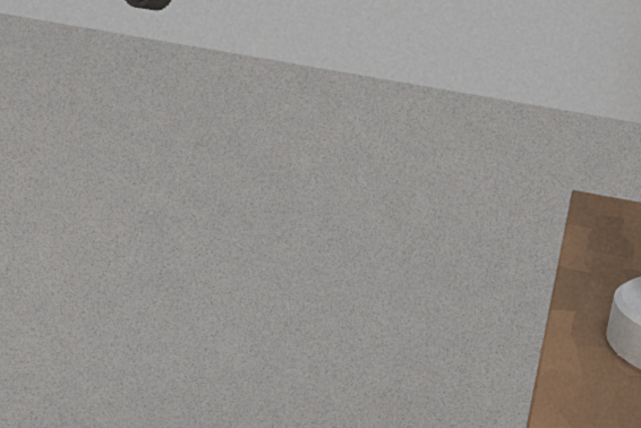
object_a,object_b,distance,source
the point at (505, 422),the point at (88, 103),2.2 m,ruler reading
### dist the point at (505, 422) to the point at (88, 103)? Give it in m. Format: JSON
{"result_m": 2.2}

